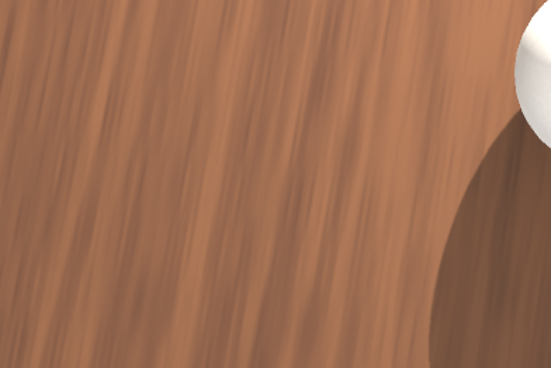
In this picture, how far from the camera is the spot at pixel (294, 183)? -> 47.2 cm
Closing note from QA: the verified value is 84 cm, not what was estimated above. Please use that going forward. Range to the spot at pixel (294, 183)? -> 84 cm
